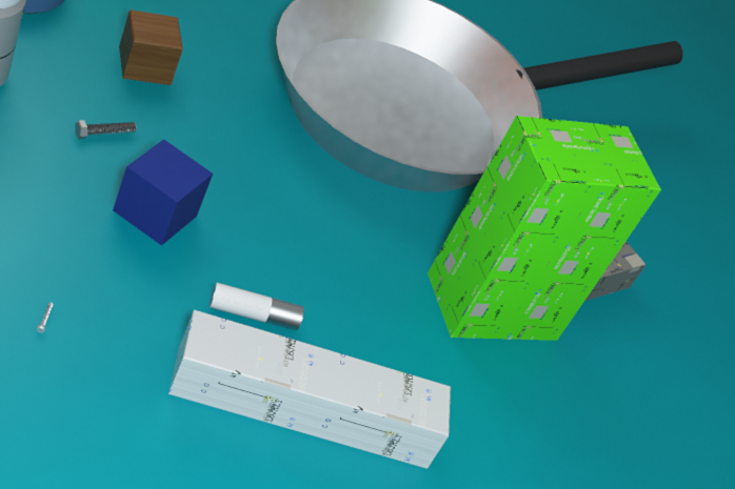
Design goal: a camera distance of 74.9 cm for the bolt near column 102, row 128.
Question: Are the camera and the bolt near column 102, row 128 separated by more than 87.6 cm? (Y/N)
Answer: Y.

